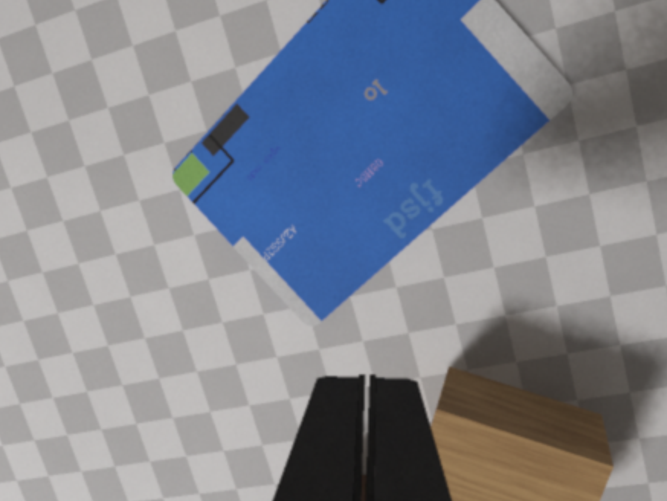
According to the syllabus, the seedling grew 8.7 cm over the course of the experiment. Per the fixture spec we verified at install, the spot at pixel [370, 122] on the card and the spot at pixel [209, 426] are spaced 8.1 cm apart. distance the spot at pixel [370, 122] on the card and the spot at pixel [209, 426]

8.1 cm

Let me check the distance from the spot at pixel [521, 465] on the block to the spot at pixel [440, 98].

7 cm

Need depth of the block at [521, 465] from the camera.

11.8 cm

